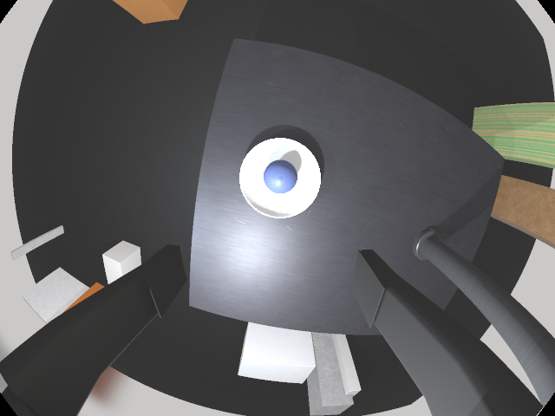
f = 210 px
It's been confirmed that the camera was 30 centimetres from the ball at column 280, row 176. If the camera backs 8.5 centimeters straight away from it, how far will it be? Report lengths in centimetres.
Going by the figure you gave, it's 38.5 centimeters.
